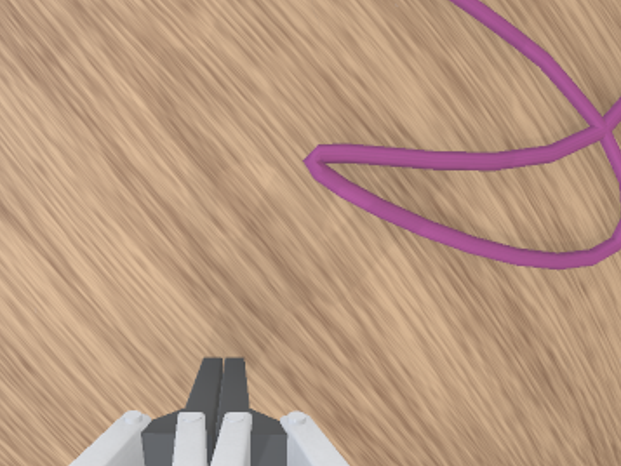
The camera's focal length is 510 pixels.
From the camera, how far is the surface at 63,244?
15.6 centimetres.
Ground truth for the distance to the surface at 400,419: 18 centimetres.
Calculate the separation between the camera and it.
18 centimetres.
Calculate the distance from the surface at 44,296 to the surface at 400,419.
13.9 centimetres.
